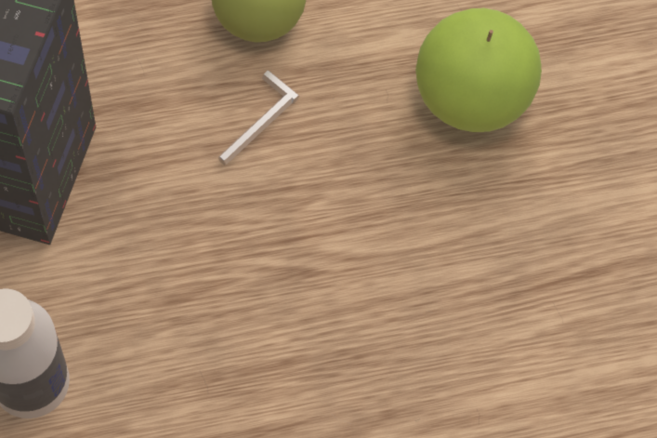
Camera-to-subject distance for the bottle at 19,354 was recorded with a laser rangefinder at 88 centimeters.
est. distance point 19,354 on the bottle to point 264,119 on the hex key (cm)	30
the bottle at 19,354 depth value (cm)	88
